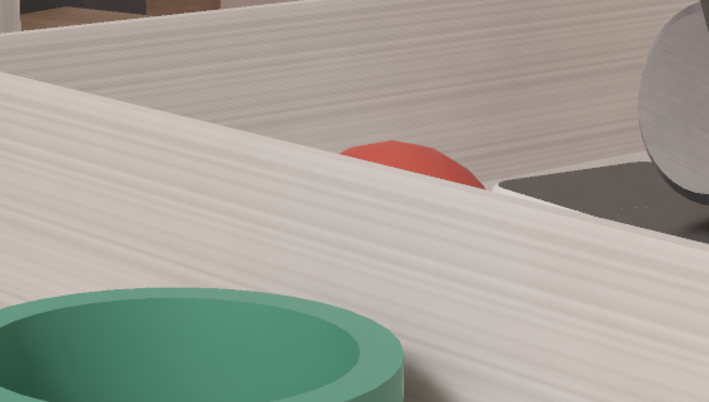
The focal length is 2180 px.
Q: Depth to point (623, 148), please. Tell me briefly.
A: Estimated at 834 millimetres.
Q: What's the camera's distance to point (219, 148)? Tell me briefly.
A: Depth: 504 millimetres.
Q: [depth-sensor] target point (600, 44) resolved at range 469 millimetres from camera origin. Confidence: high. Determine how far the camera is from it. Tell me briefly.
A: It's 469 millimetres away.
